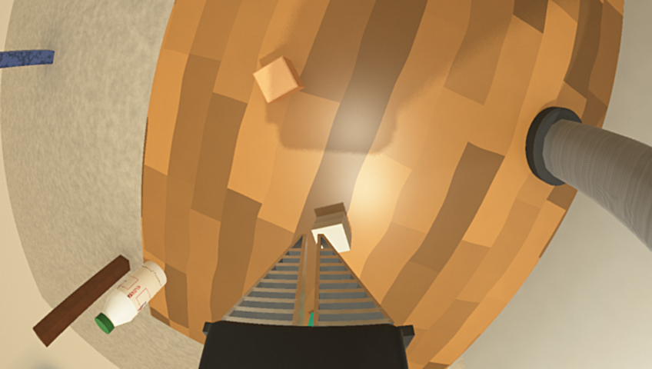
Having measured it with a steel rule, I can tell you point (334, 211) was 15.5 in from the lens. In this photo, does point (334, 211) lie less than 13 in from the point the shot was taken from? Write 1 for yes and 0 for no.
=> 0
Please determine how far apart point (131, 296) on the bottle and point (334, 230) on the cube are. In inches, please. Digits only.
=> 16.6
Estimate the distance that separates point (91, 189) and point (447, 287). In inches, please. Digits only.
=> 120.1
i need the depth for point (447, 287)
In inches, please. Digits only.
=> 16.2
